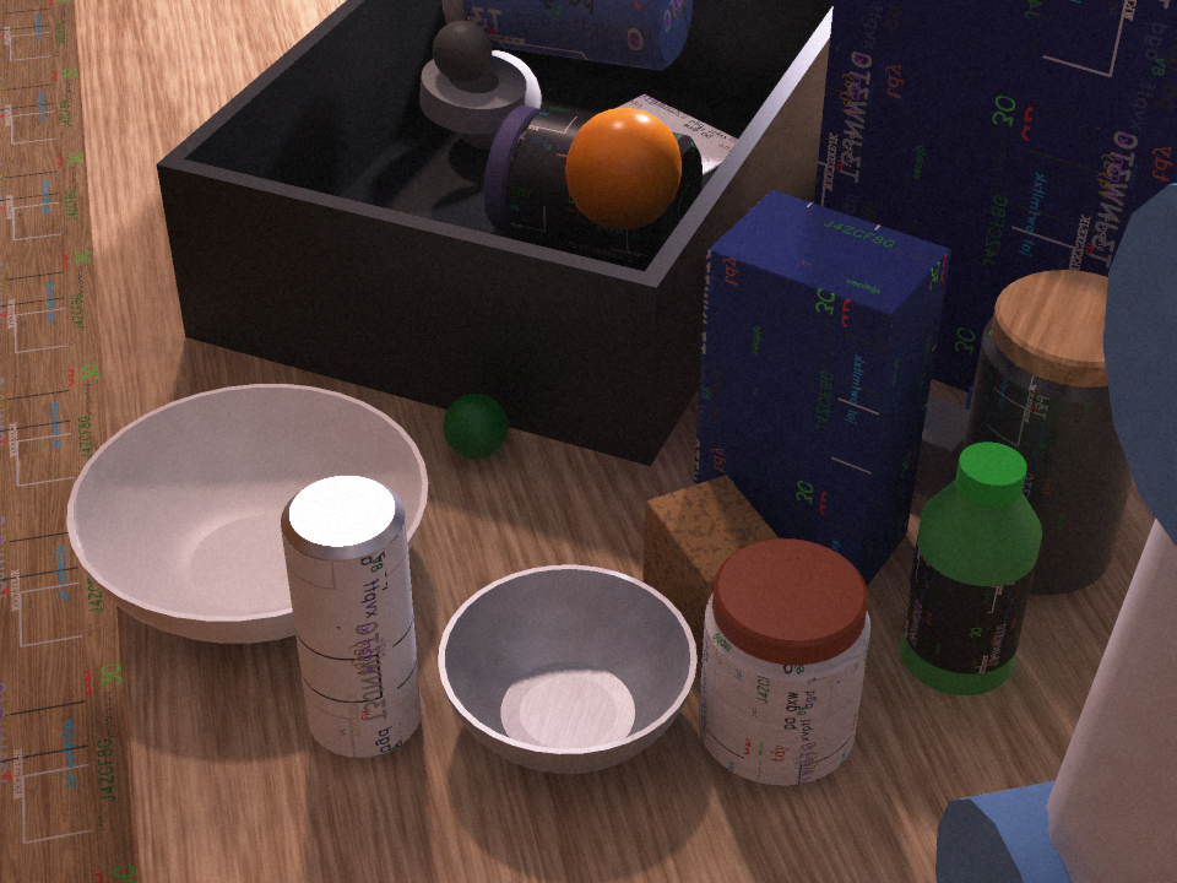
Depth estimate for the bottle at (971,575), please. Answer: approx. 832mm
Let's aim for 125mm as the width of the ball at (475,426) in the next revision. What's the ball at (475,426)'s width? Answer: approx. 35mm
